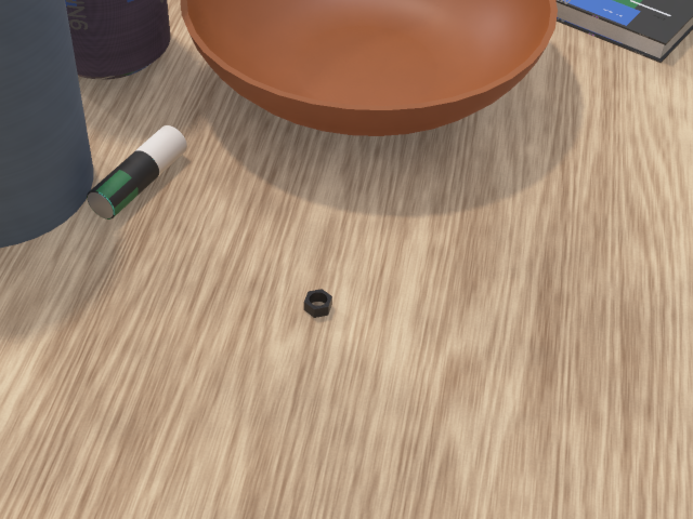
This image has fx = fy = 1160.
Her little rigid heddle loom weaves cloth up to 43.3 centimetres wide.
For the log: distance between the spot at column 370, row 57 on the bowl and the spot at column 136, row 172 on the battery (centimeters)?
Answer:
13.7 centimetres
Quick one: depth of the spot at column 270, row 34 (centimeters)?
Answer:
55.7 centimetres
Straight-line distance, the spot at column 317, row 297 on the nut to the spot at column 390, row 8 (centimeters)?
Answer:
19.7 centimetres
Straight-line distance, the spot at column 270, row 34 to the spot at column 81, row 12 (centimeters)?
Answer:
9.4 centimetres
